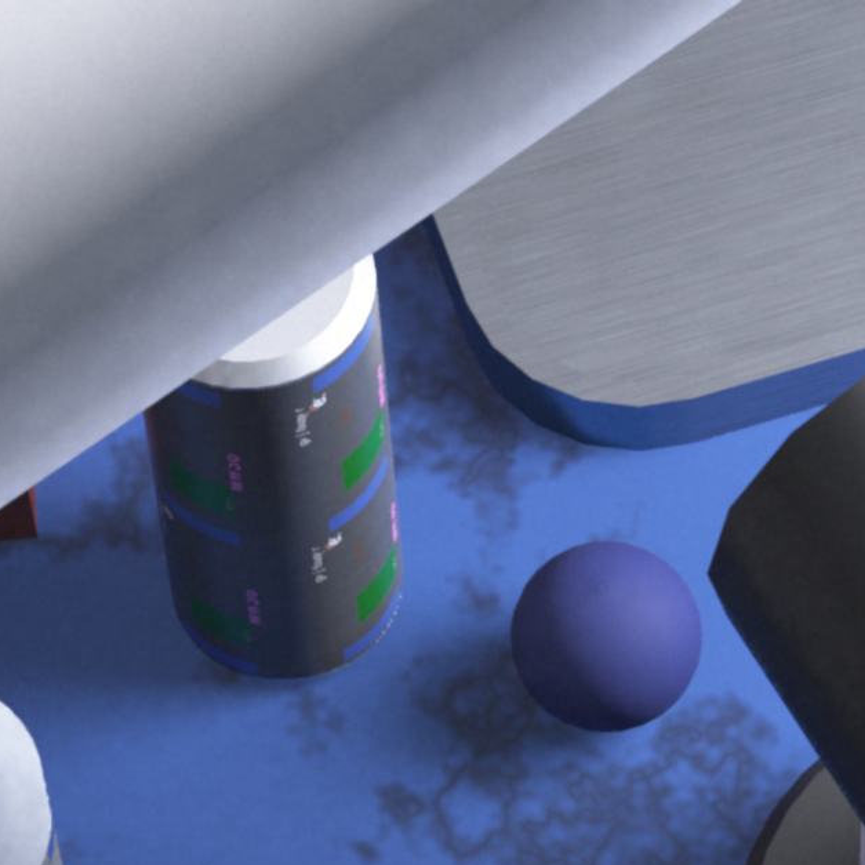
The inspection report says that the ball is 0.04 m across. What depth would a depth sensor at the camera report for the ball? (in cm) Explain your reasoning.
Real span ≈ 4.0 cm (as stated)
Edges: (511, 636), (701, 636)
Apparent span = 701 − 511 = 190 px
Focal length ≈ 6190 px
Distance from the camera = focal length × real span ÷ apparent span = 6190 × 4.0 ÷ 190 = 130.3 cm
